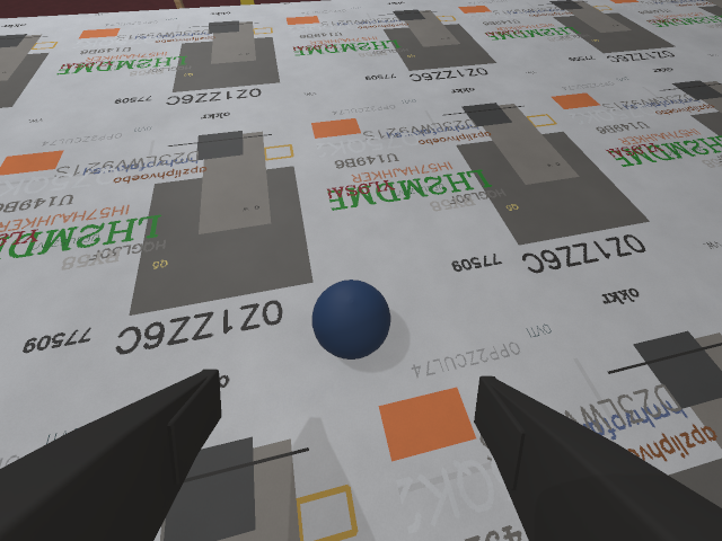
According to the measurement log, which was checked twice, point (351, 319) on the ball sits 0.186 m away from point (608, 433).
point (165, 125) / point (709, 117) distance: 0.702 m.
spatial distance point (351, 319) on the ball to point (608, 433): 0.186 m.
